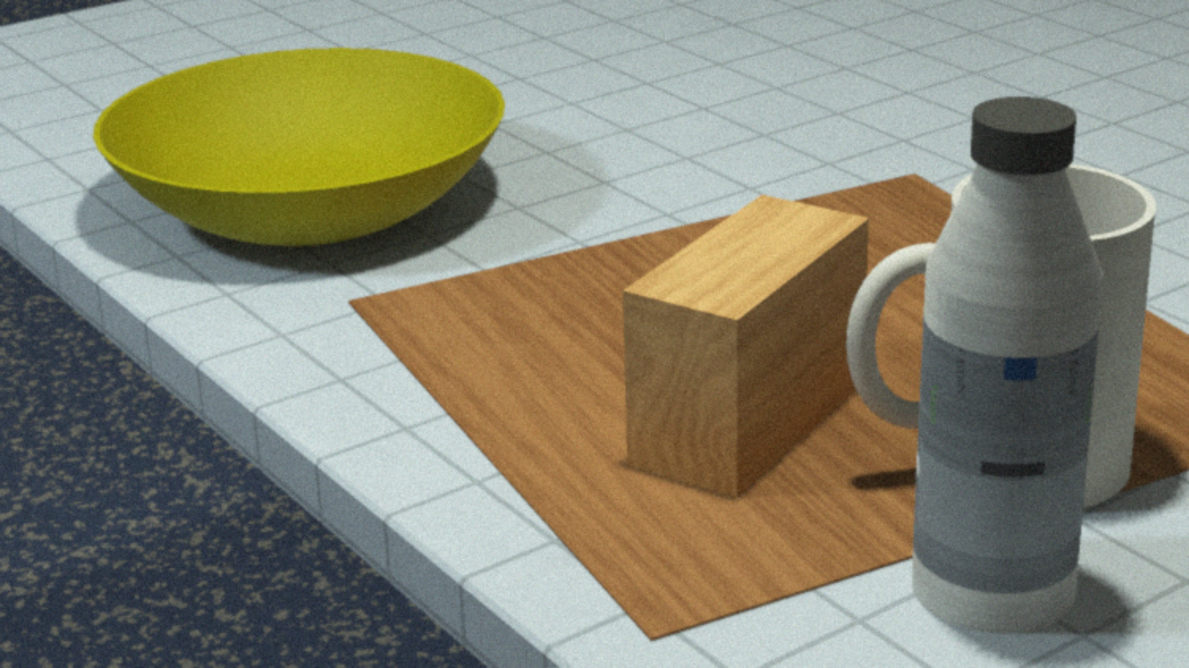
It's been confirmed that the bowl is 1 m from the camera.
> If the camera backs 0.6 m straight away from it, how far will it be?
1.6 m.
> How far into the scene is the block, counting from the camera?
0.691 m.
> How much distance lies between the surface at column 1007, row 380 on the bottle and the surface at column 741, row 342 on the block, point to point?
0.116 m.
